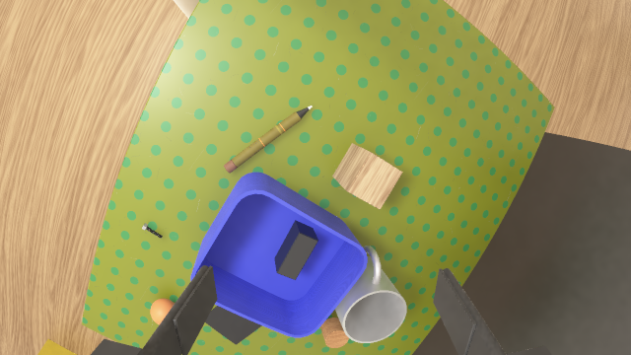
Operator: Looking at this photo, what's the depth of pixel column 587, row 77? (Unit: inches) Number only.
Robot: 50.9
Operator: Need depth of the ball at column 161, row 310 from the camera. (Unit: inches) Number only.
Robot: 16.2
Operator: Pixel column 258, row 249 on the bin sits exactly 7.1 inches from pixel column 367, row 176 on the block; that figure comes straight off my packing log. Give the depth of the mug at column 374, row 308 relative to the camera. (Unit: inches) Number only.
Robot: 17.5
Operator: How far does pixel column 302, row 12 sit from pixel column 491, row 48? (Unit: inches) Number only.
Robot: 11.4
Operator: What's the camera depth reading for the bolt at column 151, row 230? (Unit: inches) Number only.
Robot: 15.3
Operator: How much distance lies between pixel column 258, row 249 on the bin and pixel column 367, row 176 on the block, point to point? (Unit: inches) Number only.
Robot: 7.1
